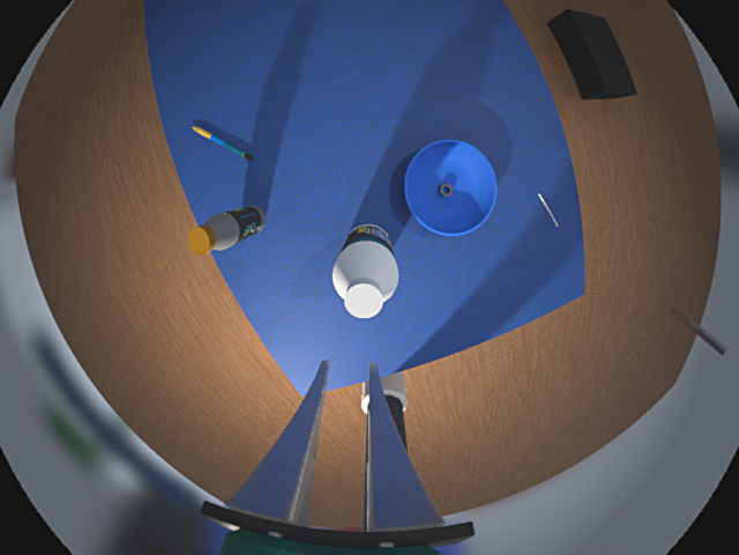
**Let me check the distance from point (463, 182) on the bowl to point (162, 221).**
about 147 cm

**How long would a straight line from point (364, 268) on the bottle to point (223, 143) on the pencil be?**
about 29.1 cm

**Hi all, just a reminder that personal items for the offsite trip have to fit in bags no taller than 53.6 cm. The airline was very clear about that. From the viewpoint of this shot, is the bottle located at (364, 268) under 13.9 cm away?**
no

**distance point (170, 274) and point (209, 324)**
about 38.1 cm

